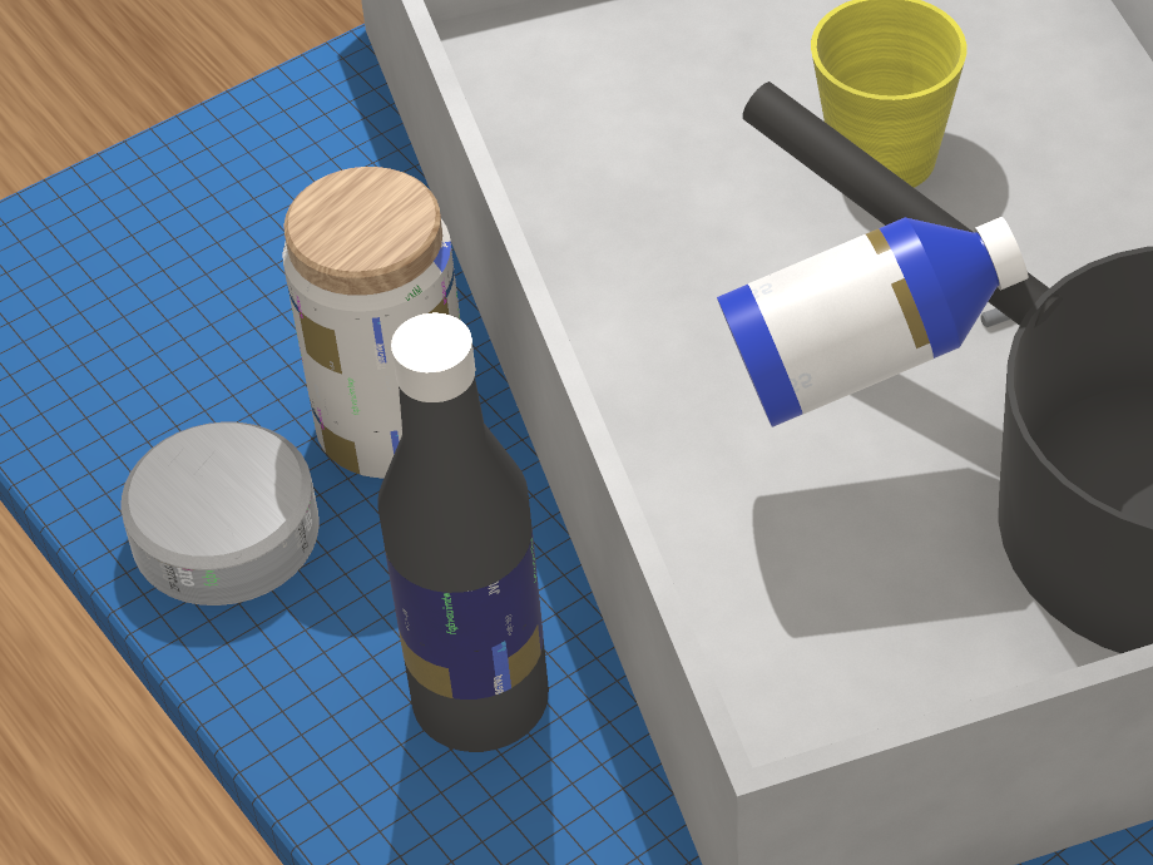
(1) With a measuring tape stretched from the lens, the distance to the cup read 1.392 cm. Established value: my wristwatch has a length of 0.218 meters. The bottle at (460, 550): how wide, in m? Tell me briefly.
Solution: Maybe 0.059 meters.
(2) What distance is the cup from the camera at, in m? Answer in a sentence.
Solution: It looks closer to 1.392 meters, so I'd double-check that 1.392 cm.
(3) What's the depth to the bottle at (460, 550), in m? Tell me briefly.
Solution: 1.058 meters.
